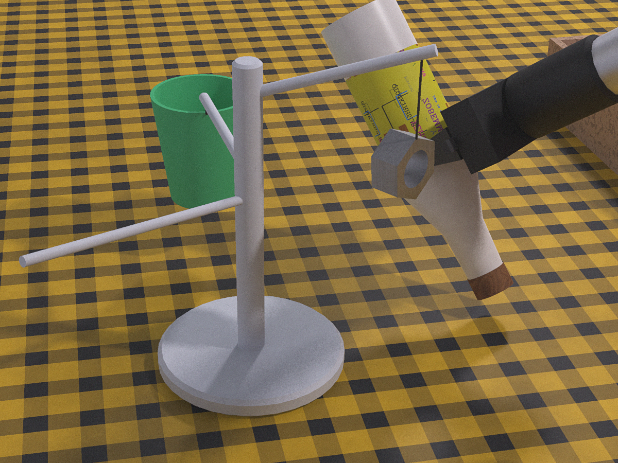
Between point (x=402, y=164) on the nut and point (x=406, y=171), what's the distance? 1.3 in
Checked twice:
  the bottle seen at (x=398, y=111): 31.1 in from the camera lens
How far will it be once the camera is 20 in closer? 11.1 in
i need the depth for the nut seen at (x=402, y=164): 26.3 in
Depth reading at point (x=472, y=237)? 31.8 in
